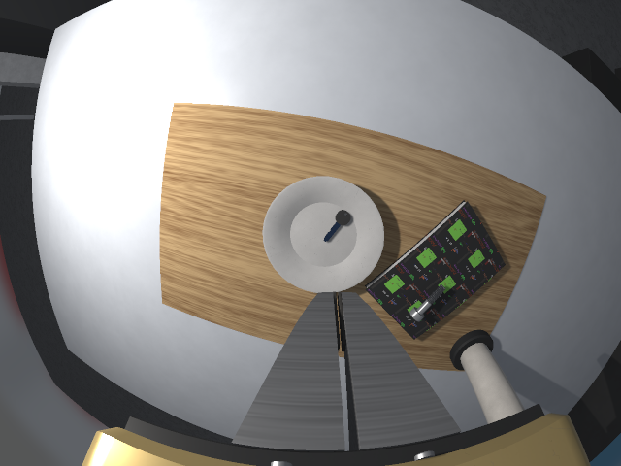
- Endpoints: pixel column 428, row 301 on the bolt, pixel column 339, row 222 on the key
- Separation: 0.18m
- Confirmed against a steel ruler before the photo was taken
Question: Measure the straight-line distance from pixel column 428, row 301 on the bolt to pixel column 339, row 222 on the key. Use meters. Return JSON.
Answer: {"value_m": 0.18}

